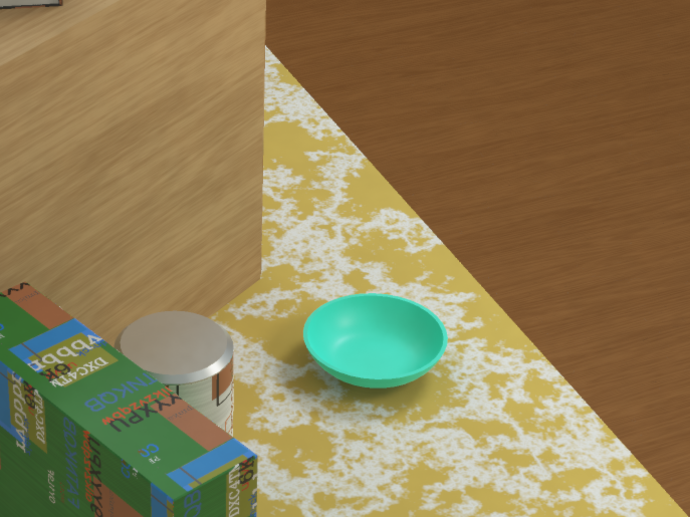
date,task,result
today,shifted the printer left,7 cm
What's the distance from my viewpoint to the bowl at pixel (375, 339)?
143.6 cm.
